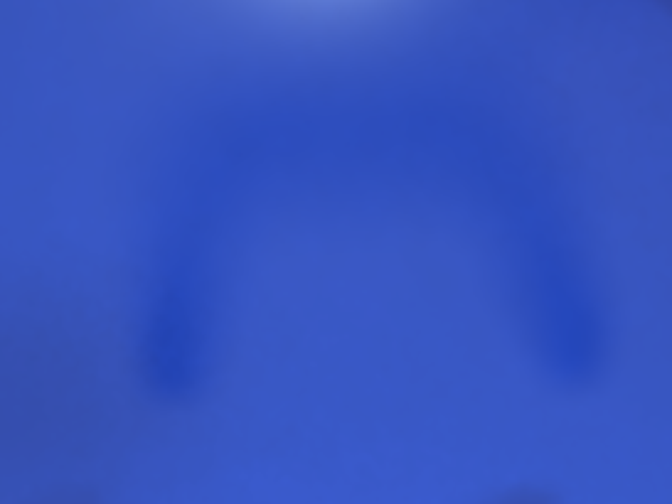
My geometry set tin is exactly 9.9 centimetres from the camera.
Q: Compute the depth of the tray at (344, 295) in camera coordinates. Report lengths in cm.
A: 11.9
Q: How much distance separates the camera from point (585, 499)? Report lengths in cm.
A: 13.7
